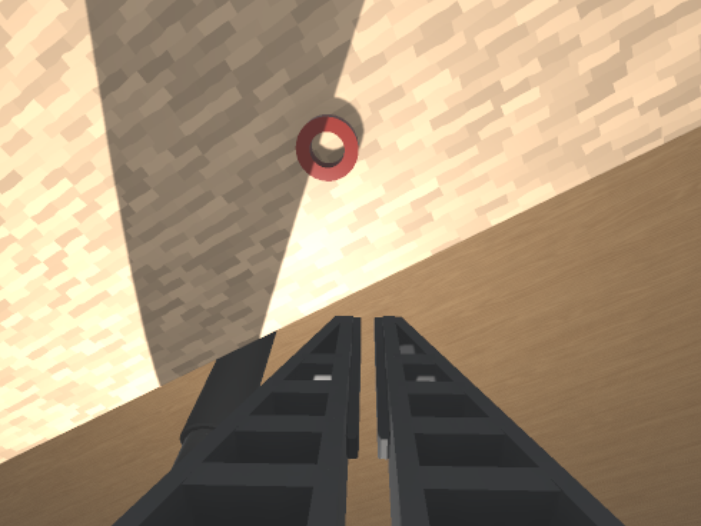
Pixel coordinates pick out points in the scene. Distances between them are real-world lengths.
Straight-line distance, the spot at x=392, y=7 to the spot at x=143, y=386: 54.3 centimetres.
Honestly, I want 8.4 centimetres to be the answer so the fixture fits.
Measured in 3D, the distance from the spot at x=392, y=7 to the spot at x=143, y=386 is 54.3 centimetres.
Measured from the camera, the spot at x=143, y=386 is 50.9 centimetres away.
